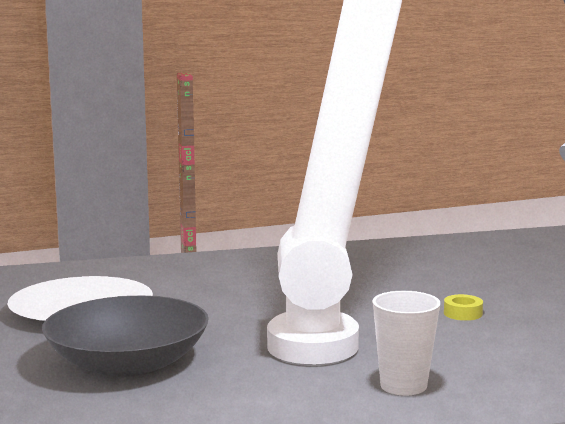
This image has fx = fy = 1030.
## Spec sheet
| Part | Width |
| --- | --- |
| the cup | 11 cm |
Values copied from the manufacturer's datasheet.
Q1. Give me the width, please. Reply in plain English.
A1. The answer is 11 cm.

